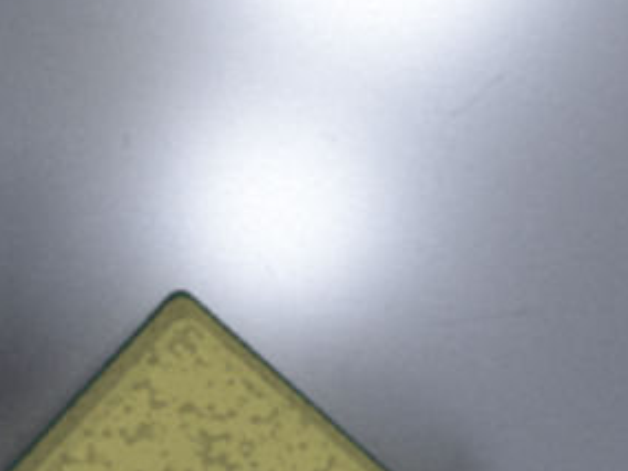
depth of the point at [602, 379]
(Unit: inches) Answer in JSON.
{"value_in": 7.3}
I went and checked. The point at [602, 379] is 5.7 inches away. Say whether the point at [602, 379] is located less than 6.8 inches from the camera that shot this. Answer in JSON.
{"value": true}
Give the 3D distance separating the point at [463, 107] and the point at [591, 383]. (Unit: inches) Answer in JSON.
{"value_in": 1.7}
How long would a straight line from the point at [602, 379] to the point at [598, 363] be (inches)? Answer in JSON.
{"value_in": 0.1}
